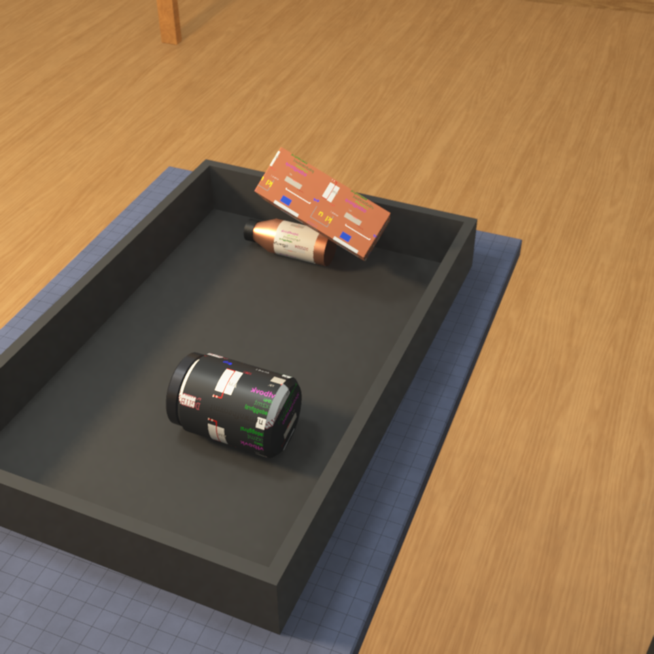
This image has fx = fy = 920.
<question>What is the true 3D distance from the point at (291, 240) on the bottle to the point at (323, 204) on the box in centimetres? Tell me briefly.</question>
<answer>About 11.9 centimeters, straight-line.</answer>
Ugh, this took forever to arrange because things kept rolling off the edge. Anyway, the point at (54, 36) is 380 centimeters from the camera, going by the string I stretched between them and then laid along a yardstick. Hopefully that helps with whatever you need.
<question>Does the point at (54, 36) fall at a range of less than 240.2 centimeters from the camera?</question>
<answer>nope</answer>
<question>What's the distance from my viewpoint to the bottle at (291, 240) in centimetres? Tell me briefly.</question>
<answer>The camera is 112.4 centimeters from the bottle at (291, 240).</answer>
